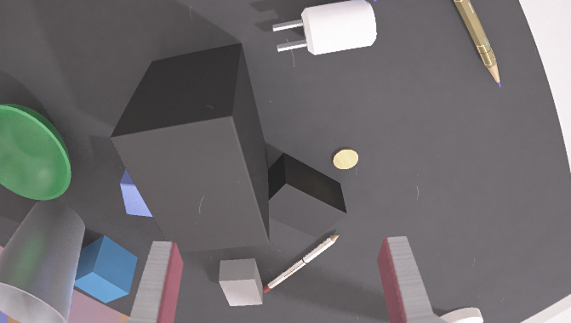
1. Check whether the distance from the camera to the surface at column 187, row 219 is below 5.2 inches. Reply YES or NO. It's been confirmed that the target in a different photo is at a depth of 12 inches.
NO
